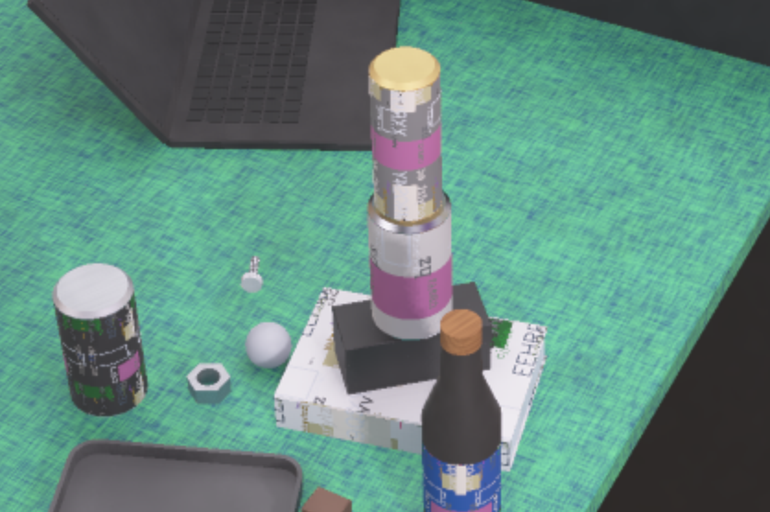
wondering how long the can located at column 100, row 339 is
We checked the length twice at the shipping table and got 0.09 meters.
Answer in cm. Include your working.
Physical span: about 9.0 cm (given)
So the length is 9.0 cm.
